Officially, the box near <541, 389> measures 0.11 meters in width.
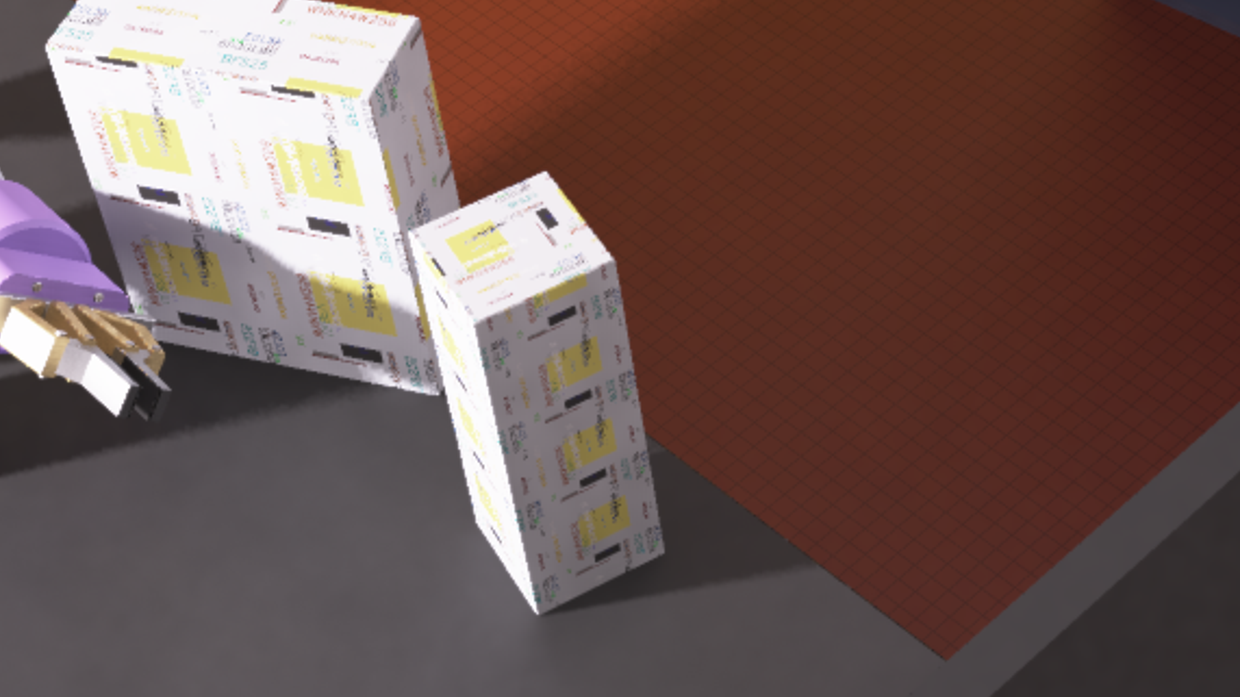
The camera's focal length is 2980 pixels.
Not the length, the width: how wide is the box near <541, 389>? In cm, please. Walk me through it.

Actual size = 11.0 cm (your figure)
So the width is 11.0 cm.
